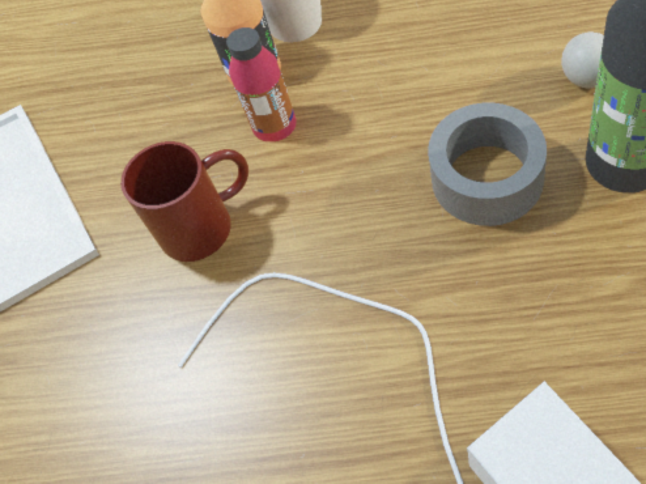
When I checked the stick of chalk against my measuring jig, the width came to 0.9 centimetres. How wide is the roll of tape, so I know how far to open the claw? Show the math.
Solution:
Depth ~ 73.9 cm
Edges: (430, 164), (544, 164)
Size in pixels = 544 - 430 = 114 px
Focal length ~ 810 px
Actual size = depth * size in pixels / focal length = 73.9 * 114 / 810 = 10.4 cm
